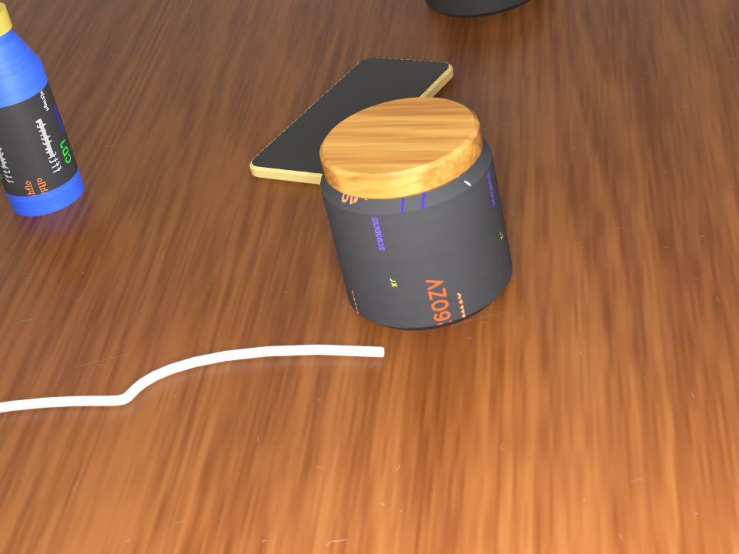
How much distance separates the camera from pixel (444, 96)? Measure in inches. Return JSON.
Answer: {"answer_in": 41}
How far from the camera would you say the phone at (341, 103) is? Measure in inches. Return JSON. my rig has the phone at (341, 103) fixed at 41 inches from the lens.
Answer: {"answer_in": 41}
